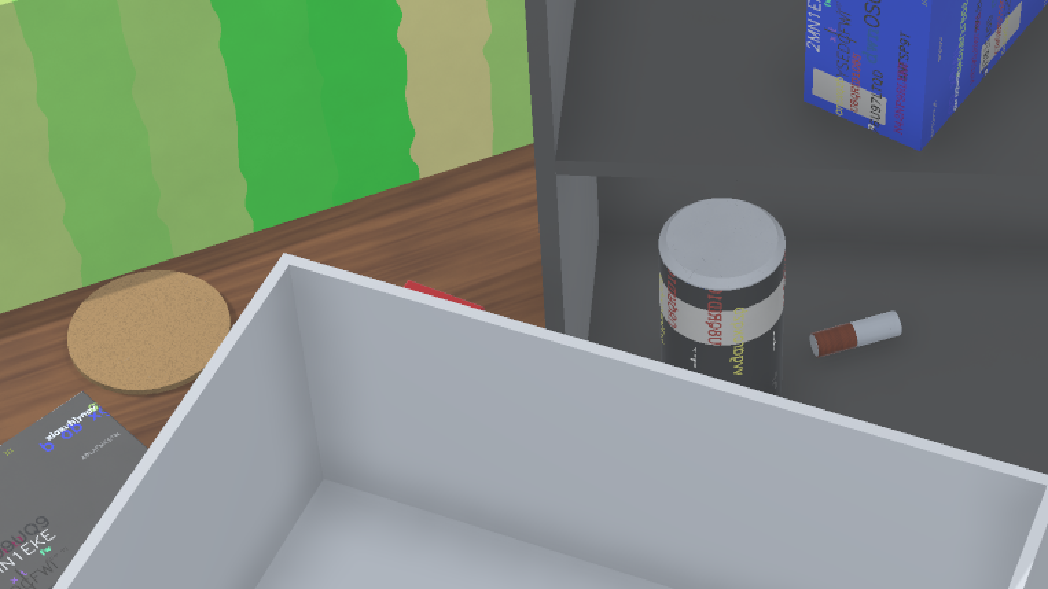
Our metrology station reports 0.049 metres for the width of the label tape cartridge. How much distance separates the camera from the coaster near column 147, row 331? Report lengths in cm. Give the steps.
True size ~ 9.1 cm
Edge pixels: (69, 352), (229, 312)
Apparent size = sqrt((229 - 69)**2 + (352 - 312)**2) = 165 px
Focal length ~ 2680 px
Depth = focal length * true size / apparent size = 2680 * 9.1 / 165 = 147.8 cm
